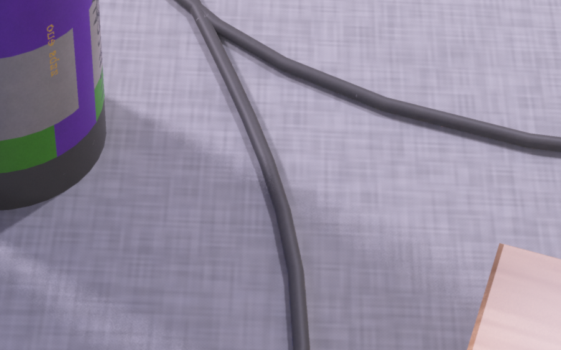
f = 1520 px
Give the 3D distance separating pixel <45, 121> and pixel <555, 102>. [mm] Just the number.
157
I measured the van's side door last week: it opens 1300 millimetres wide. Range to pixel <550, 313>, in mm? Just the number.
335
